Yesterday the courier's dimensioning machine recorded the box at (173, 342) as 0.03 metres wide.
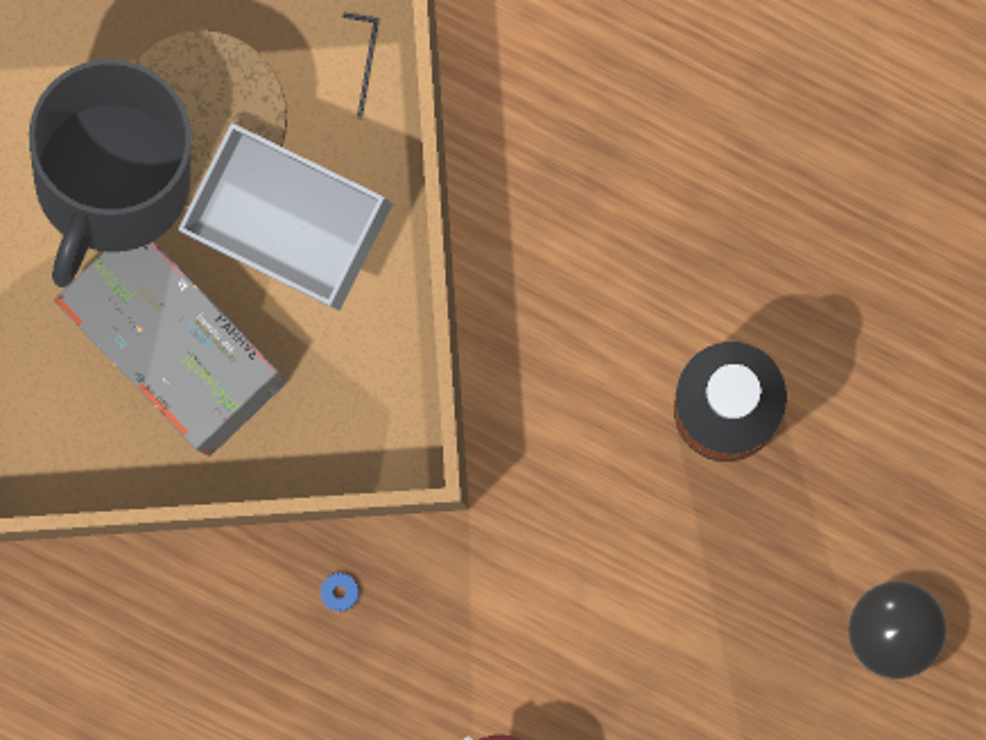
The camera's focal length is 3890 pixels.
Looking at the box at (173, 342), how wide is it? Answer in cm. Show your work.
Actual size ≈ 3.0 cm (from the question)
There's nothing to calculate: the width is 3.0 cm.
